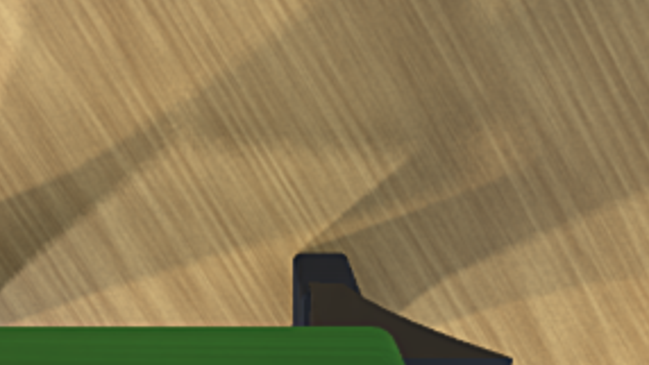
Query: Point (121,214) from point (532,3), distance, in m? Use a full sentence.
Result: As the crow flies, point (121,214) to point (532,3) is 0.076 m.
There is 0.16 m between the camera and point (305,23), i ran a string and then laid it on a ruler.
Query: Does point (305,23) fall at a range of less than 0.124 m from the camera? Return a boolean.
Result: False
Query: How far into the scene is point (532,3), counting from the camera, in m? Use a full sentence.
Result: The distance between the lens and point (532,3) is 0.161 m.
